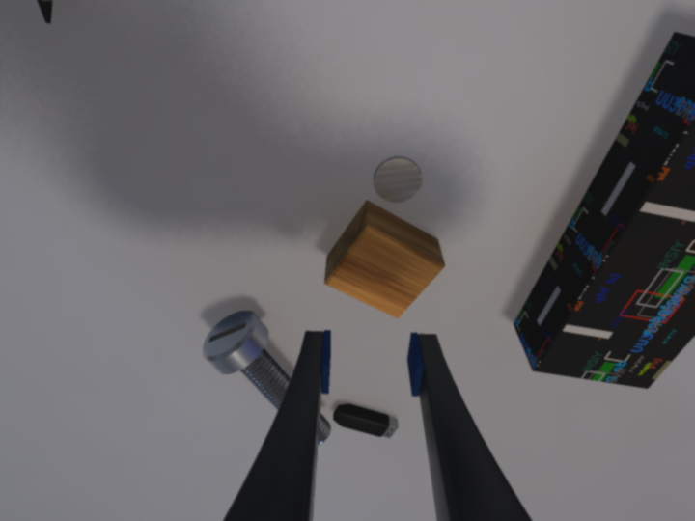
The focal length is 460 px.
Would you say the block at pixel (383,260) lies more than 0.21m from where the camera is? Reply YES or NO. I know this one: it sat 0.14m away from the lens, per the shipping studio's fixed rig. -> NO
